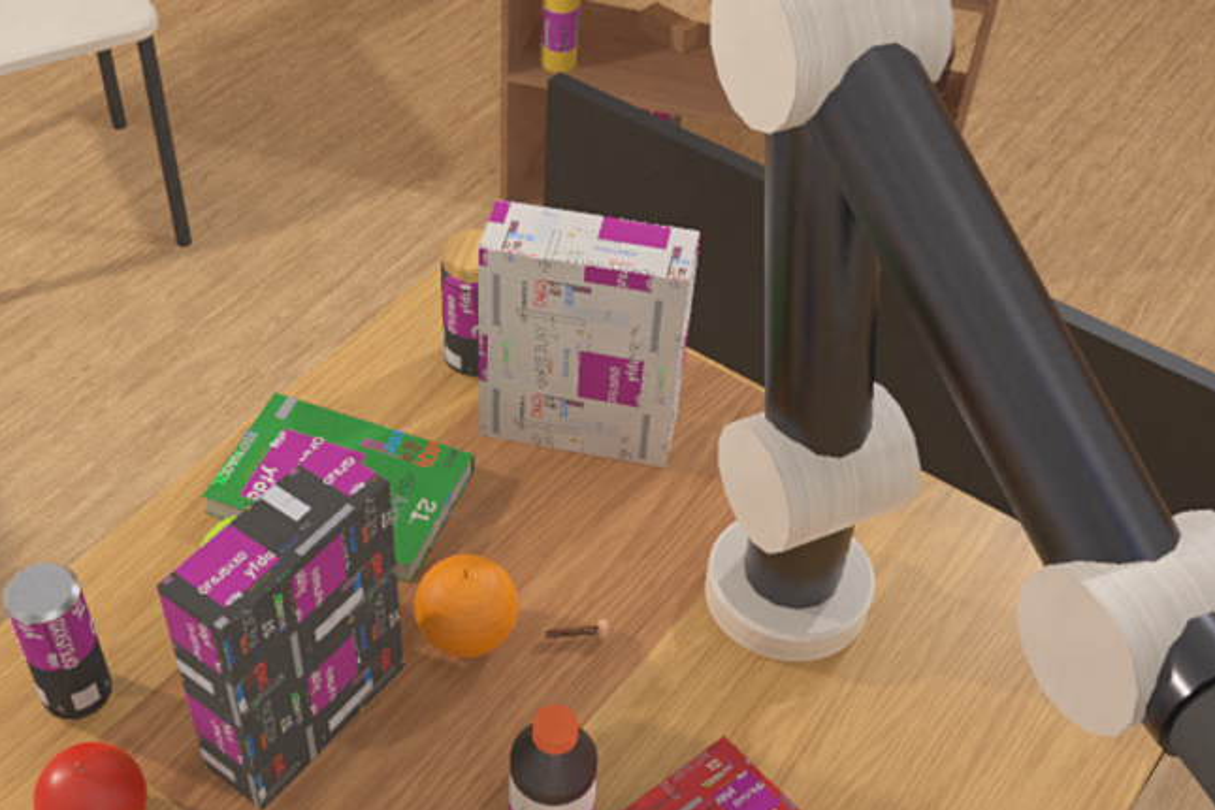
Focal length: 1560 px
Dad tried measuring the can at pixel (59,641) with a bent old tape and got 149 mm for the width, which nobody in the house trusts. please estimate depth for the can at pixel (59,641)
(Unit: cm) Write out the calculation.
True size ≈ 5.1 cm
Opposite edges: (23, 653), (95, 629)
Size in the image = √((95 − 23)² + (653 − 629)²) = 76 px
Depth = focal length × true size / size in the image = 1560 × 5.1 / 76 = 104.7 cm
